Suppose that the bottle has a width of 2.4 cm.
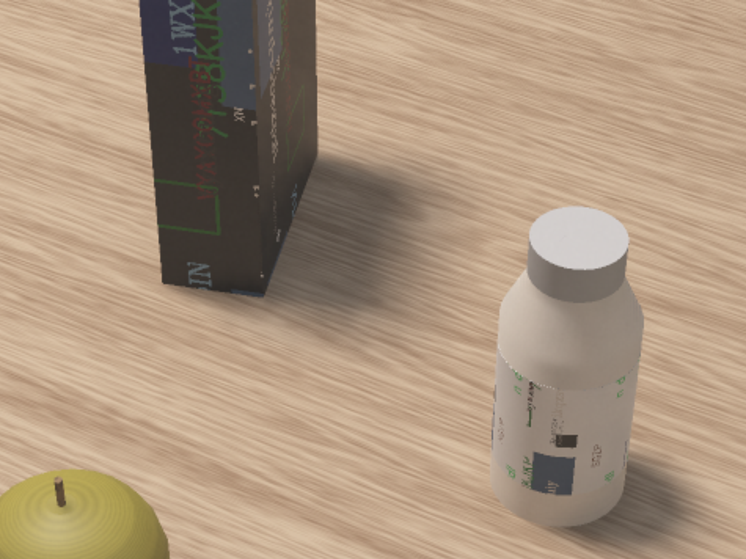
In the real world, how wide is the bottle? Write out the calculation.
Physical span: about 2.4 cm (as stated)
No estimate is needed, so the answer is 2.4 cm.
